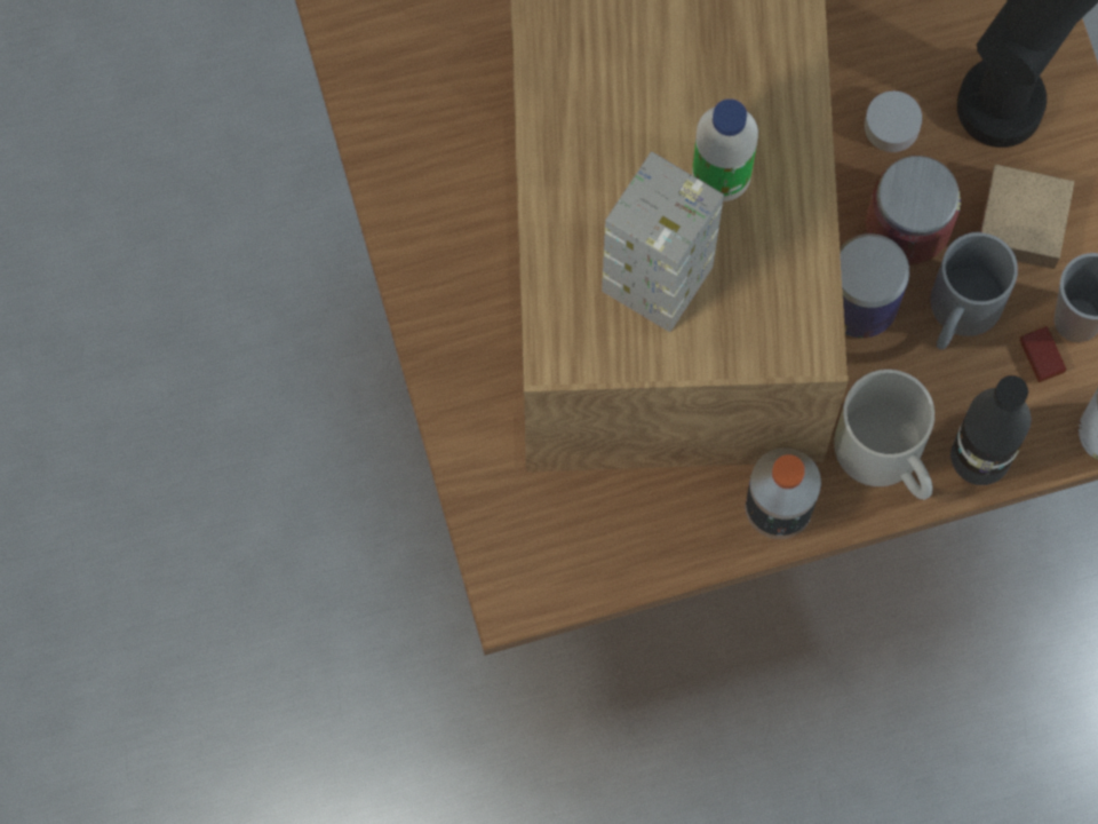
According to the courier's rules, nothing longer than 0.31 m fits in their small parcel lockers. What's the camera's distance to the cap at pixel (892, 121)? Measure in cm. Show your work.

Actual size ~ 5.6 cm
Edges: (865, 121), (921, 121)
Size in the image = 921 - 865 = 56 px
Focal length ~ 3400 px
Depth = focal length * actual size / size in the image = 3400 * 5.6 / 56 = 340.0 cm
